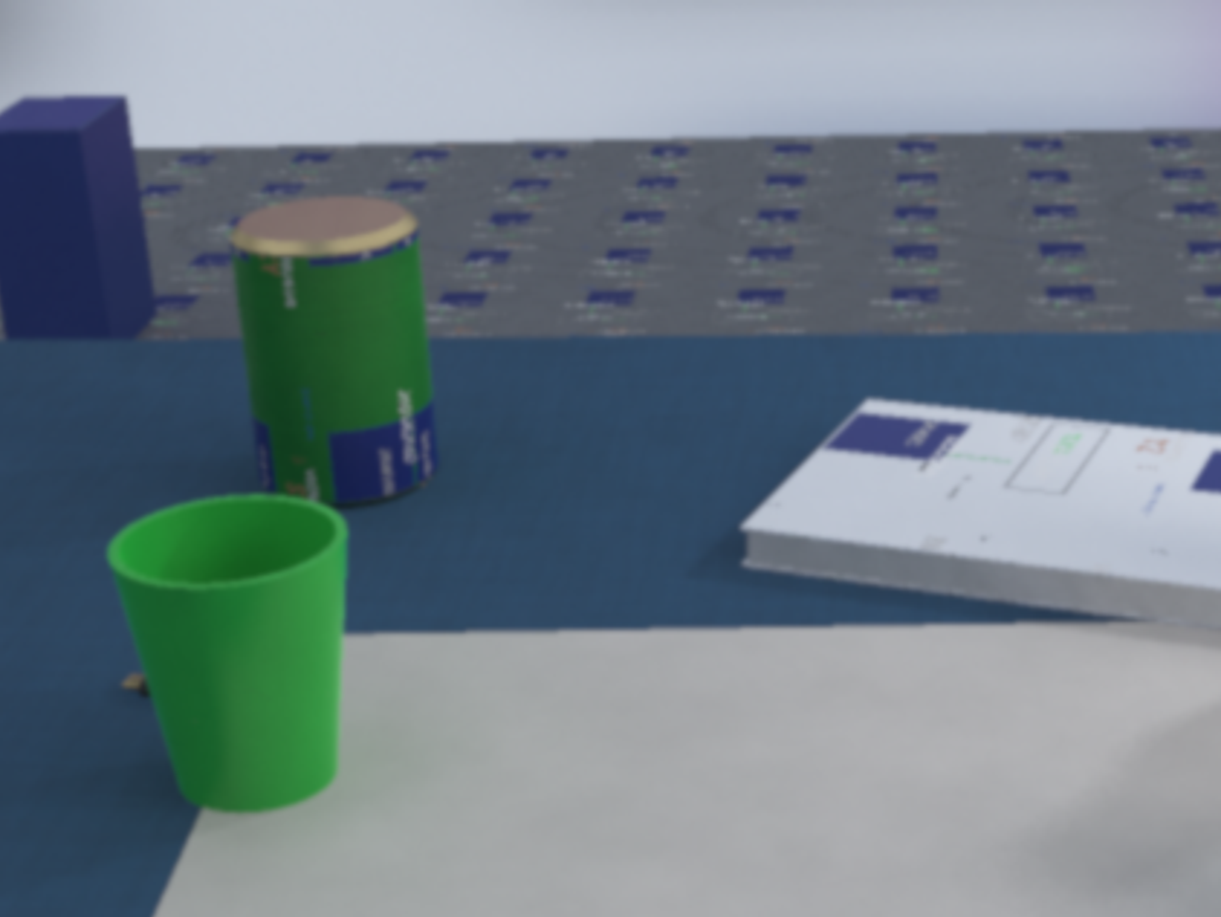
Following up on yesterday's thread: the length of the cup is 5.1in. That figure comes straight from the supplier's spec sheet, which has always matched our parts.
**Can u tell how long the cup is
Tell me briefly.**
It's 5.1in.

